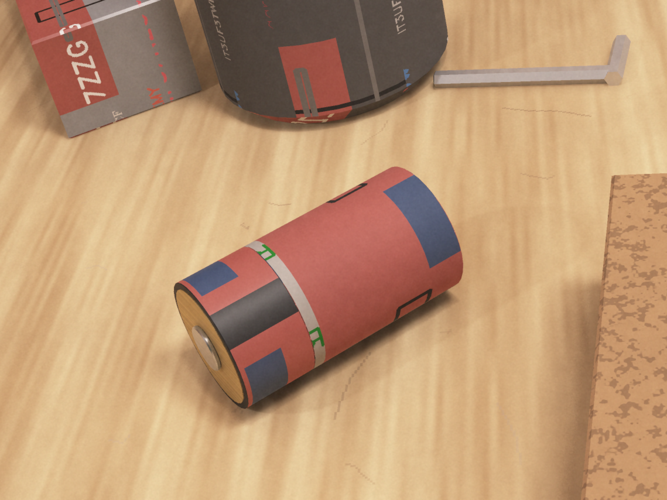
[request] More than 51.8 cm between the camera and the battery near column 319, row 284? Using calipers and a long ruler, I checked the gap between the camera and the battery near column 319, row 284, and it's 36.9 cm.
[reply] nope
